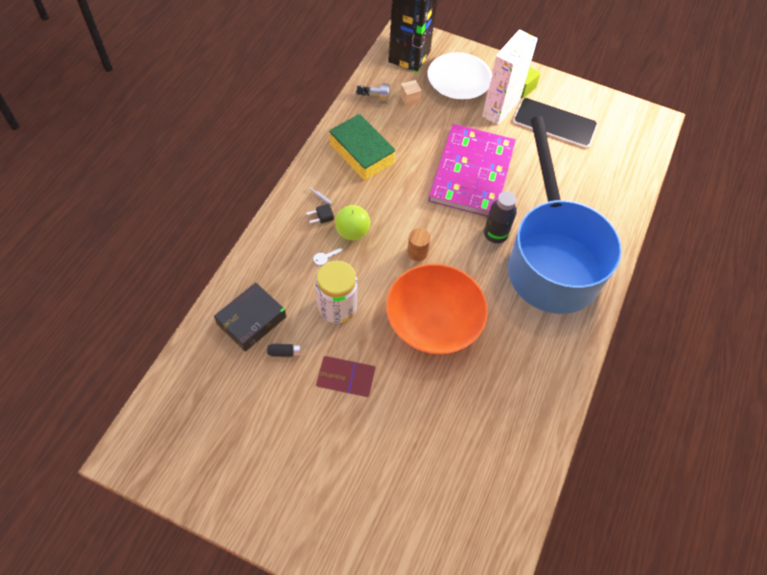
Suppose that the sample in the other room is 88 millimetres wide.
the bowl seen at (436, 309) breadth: 158 millimetres
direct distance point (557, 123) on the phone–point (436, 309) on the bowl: 493 millimetres
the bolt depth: 1383 millimetres
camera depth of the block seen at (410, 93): 1378 millimetres
